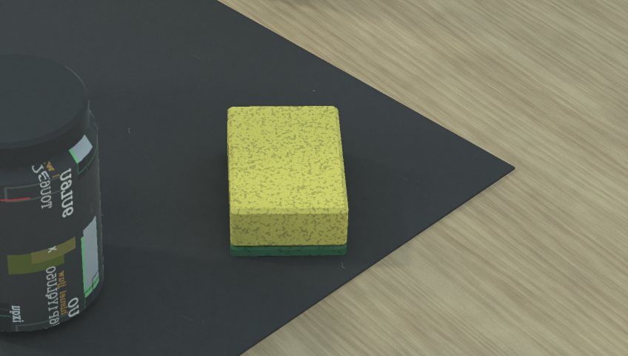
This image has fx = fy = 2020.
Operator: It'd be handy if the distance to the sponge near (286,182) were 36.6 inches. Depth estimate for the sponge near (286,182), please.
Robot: 39.9 inches
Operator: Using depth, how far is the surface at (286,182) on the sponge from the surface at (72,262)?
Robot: 5 inches
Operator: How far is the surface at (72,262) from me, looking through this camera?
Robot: 37.2 inches
